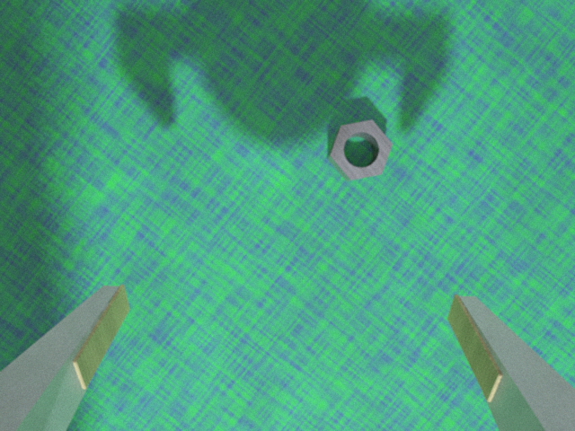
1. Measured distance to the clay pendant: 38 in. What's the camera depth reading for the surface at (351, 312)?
7.6 in
